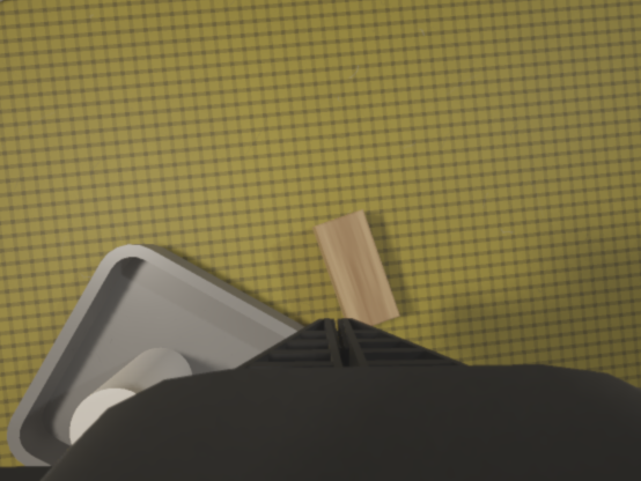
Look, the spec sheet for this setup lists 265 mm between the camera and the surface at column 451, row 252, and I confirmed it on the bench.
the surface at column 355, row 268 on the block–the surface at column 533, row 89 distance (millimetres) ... 190
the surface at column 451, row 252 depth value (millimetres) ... 265
